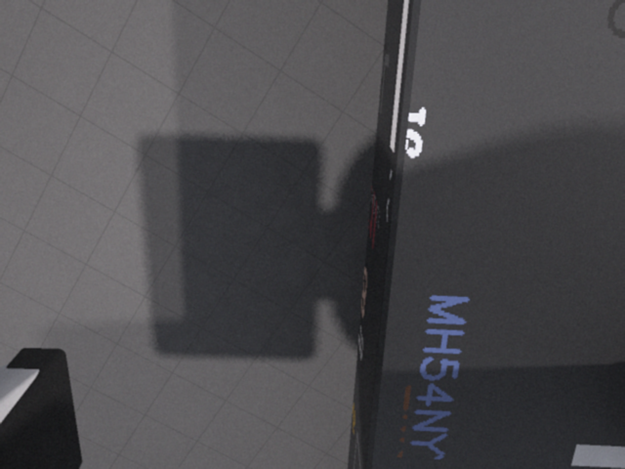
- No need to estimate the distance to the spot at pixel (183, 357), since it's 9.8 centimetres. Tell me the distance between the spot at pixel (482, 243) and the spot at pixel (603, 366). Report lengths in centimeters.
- 2.3 centimetres
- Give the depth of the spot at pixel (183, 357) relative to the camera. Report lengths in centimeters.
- 9.8 centimetres
